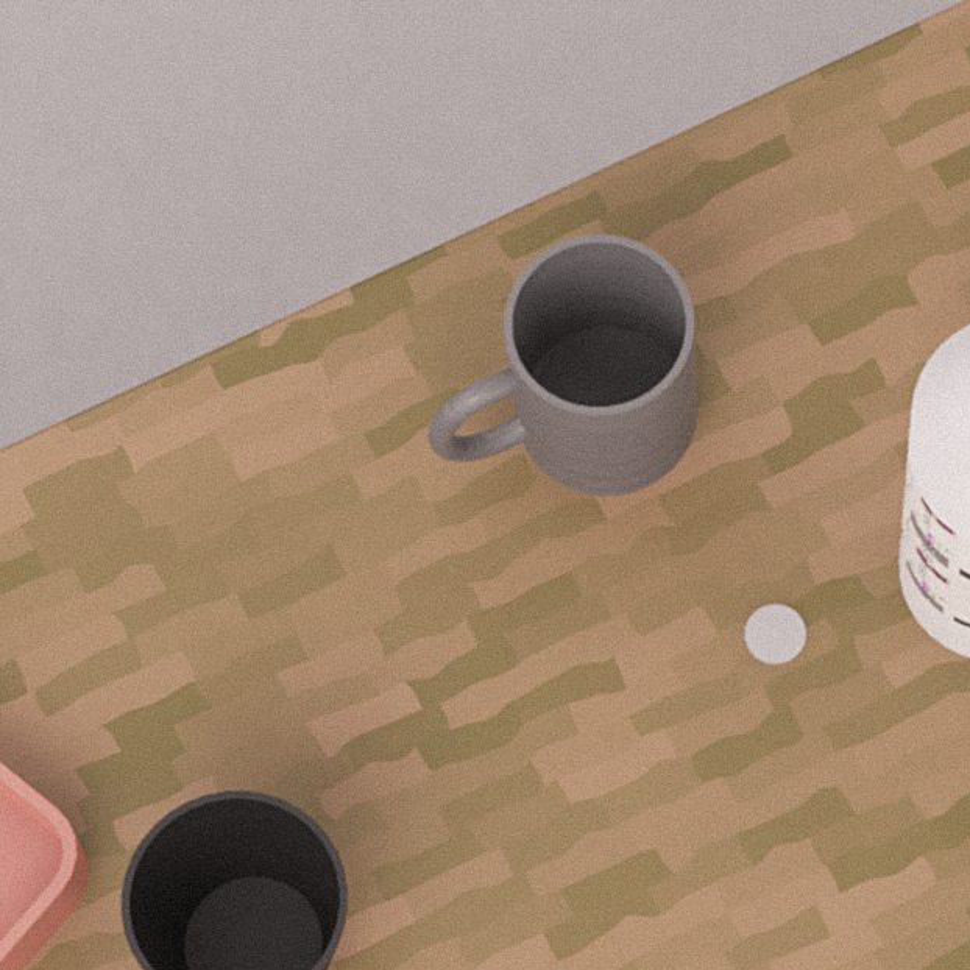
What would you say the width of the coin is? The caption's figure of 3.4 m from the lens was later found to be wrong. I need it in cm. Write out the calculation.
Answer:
Depth ≈ 201.9 cm
Endpoints: (744, 633), (805, 633)
Apparent span = 805 − 744 = 61 px
Focal length ≈ 5320 px
True span = depth × apparent span / focal length = 201.9 × 61 / 5320 = 2.3 cm
